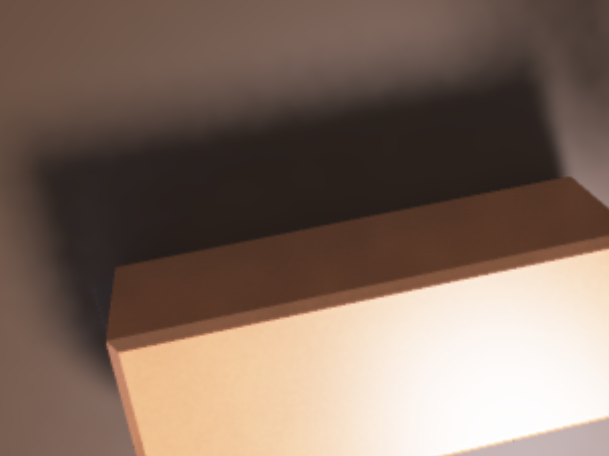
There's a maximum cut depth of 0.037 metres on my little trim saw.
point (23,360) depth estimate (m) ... 0.164
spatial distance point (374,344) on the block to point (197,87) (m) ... 0.046
